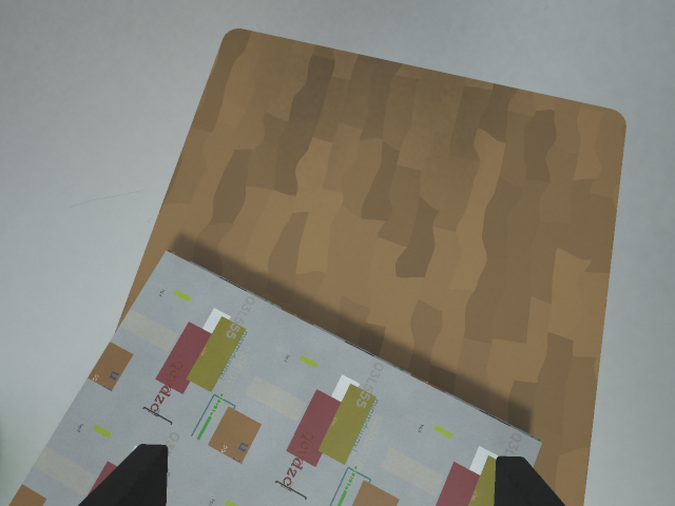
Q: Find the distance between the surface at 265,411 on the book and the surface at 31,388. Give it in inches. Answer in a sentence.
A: The direct distance between the surface at 265,411 on the book and the surface at 31,388 works out to 5.1 inches.
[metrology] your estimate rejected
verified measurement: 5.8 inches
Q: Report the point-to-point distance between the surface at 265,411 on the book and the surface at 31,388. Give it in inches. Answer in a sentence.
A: The surface at 265,411 on the book and the surface at 31,388 are 5.8 inches apart.
